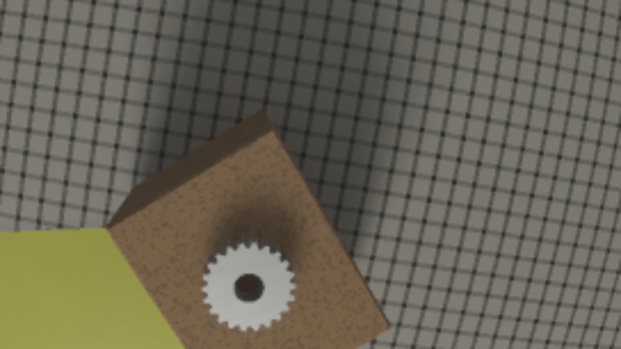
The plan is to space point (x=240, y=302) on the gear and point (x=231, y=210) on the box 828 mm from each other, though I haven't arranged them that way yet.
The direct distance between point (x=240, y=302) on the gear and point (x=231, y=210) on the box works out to 24 mm.
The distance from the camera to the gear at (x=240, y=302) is 178 mm.
